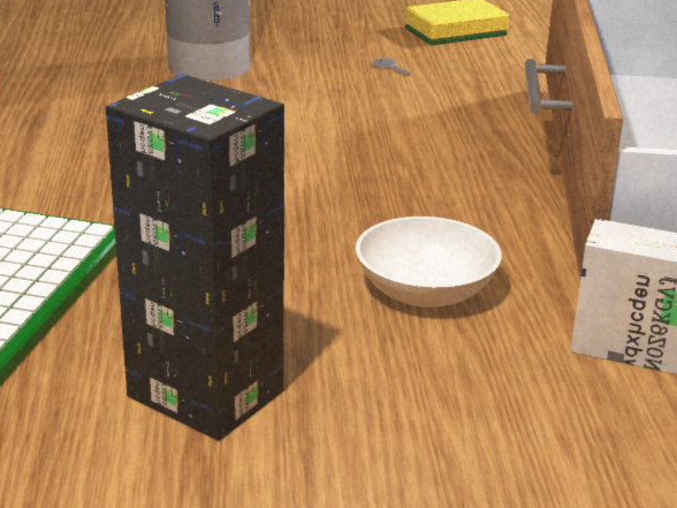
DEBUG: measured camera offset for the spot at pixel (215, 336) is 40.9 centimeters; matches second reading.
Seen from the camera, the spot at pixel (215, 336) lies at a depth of 40.9 centimeters.
